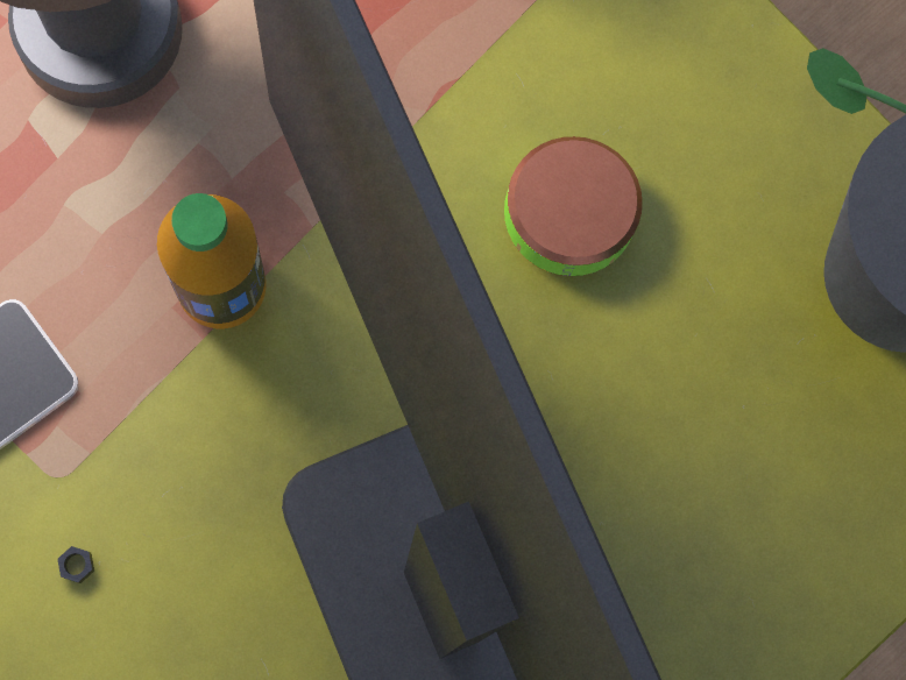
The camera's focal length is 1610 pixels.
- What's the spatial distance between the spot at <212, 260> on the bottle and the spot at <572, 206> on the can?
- about 24 centimeters
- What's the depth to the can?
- about 101 centimeters
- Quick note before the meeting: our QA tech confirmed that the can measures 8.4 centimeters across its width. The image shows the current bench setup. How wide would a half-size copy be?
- 4.2 centimeters
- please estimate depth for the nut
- about 98 centimeters
